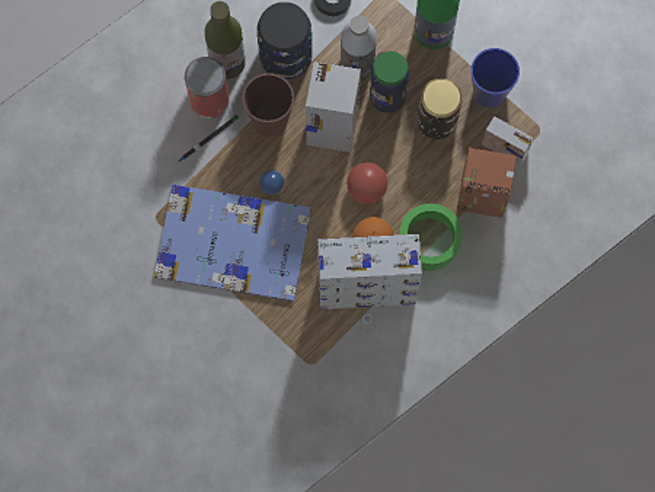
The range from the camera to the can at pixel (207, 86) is 9 feet.
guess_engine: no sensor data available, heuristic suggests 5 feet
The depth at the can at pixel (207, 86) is 9 feet.
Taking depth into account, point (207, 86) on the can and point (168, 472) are 2 feet apart.
